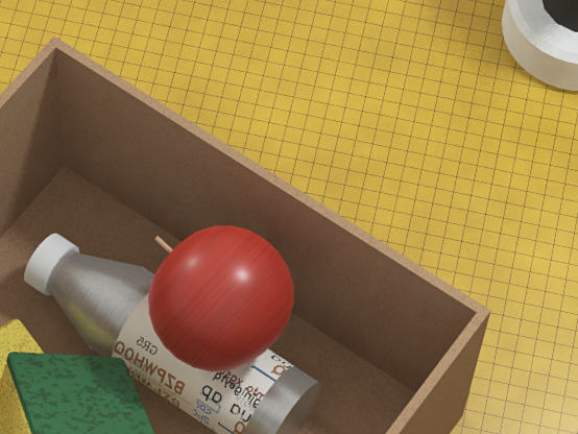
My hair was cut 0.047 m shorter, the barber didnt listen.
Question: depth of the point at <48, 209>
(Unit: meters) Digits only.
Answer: 1.27

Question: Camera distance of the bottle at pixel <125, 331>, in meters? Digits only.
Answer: 1.19

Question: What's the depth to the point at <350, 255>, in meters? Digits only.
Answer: 1.16

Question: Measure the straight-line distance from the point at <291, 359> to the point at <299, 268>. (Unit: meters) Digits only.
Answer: 0.06

